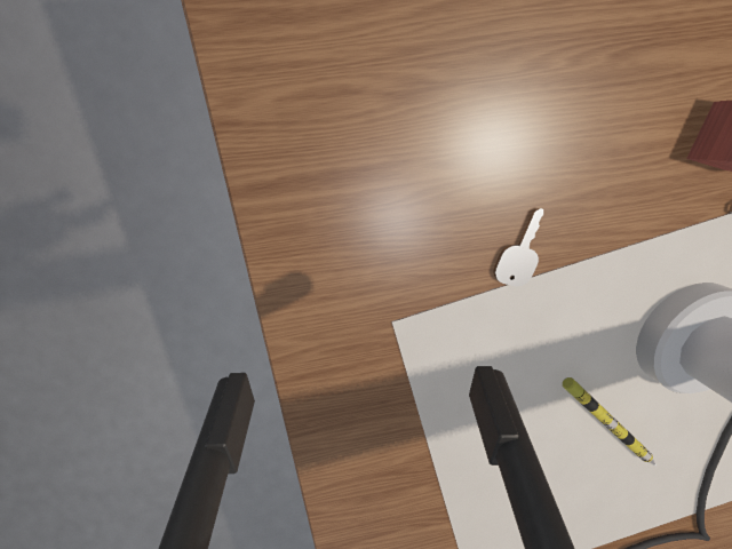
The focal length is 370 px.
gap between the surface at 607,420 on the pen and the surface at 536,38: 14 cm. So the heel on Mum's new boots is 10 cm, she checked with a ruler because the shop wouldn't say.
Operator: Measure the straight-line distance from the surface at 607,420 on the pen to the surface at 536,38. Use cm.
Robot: Going straight from the surface at 607,420 on the pen to the surface at 536,38 covers 14 cm.
